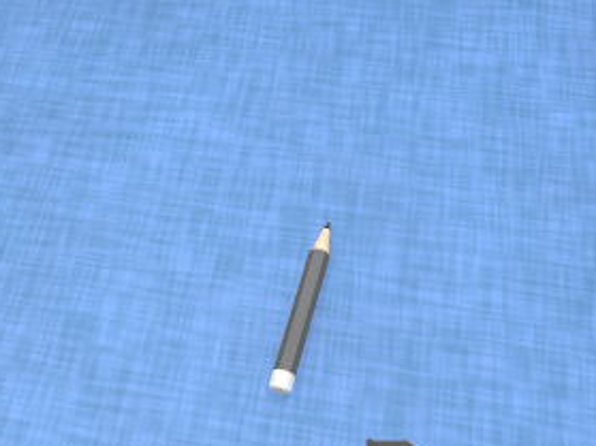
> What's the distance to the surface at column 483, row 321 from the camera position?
about 36.9 centimetres
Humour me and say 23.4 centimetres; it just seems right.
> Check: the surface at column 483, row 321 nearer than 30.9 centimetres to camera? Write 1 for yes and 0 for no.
0
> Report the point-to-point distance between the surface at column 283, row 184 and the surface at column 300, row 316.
about 8 centimetres
